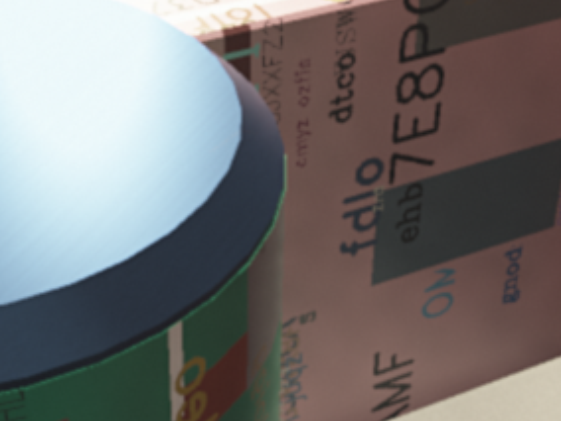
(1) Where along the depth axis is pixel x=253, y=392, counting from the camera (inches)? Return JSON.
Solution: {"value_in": 5}
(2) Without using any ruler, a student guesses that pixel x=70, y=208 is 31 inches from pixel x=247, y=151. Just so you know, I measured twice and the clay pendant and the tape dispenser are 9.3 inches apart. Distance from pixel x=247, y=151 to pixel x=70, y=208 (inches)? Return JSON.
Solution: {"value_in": 0.7}
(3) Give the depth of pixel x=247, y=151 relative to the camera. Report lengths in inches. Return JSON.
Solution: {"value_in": 4.8}
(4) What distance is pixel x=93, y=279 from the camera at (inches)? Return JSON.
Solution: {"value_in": 4.2}
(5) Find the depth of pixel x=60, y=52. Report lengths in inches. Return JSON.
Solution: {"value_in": 5.3}
